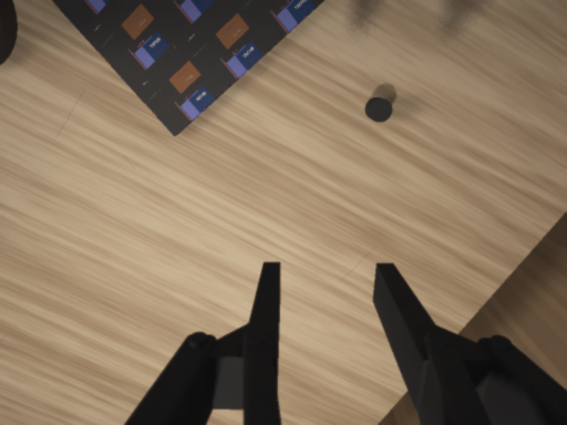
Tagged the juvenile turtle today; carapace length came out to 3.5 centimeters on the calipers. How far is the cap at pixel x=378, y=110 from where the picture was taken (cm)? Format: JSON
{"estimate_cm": 27.9}
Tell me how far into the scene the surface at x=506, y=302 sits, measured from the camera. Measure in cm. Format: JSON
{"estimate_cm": 46.7}
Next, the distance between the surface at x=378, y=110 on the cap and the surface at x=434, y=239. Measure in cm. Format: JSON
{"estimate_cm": 13.3}
